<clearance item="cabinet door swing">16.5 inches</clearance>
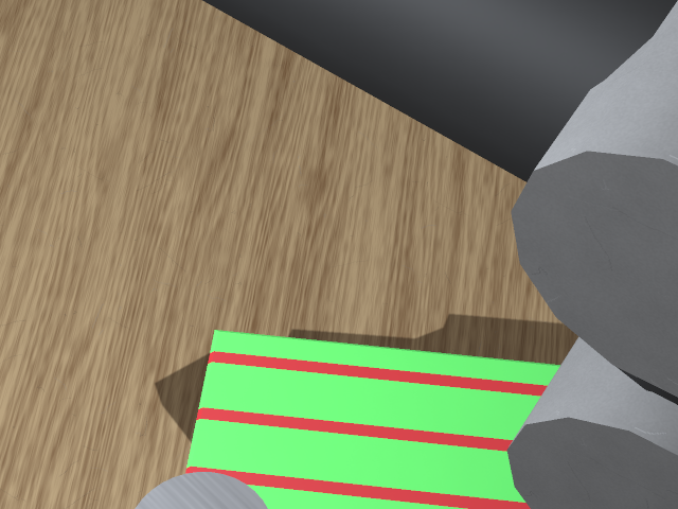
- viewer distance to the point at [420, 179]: 64.3 inches
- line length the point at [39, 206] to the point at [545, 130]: 49.3 inches
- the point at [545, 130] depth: 16.2 inches
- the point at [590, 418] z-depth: 17.9 inches
